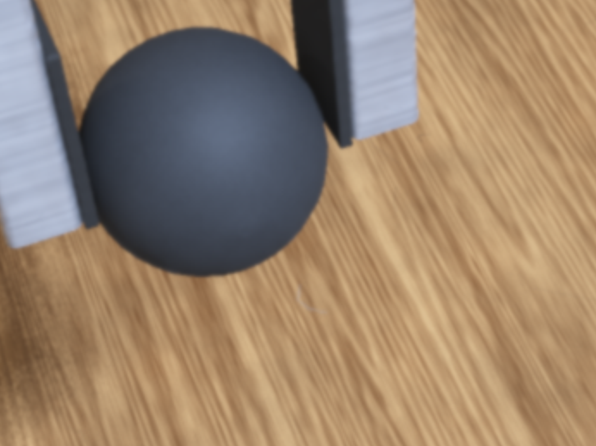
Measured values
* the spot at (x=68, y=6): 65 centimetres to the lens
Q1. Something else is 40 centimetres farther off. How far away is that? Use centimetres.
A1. 105 centimetres

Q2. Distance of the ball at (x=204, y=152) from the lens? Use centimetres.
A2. 24 centimetres

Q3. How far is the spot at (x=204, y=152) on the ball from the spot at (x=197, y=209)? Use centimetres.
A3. 1 centimetre

